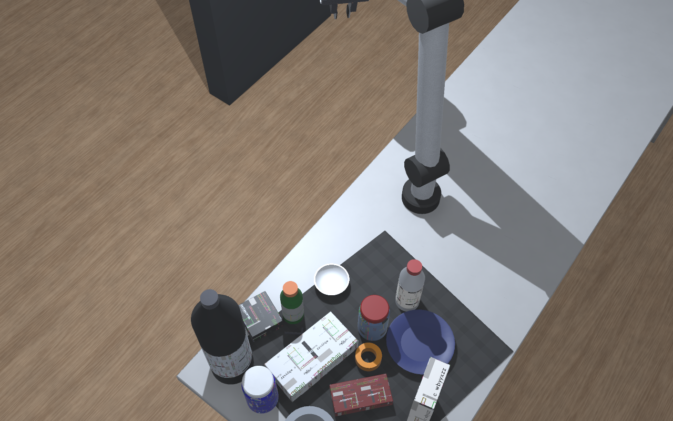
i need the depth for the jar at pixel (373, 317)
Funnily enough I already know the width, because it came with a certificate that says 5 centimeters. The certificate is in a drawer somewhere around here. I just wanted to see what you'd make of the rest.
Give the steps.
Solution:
True span: about 5.0 cm (given)
Edges: (359, 315), (388, 320)
Span in pixels = sqrt((388 - 359)^2 + (320 - 315)^2) = 29 px
Focal length: about 670 px
Depth = focal length * true span / span in pixels = 670 * 5.0 / 29 = 115.5 cm
